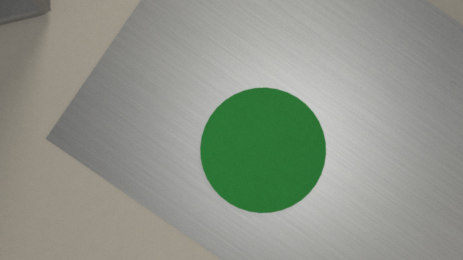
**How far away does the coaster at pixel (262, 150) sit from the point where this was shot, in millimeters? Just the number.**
405

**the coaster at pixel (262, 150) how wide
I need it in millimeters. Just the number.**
89

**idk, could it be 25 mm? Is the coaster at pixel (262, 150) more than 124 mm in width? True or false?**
false

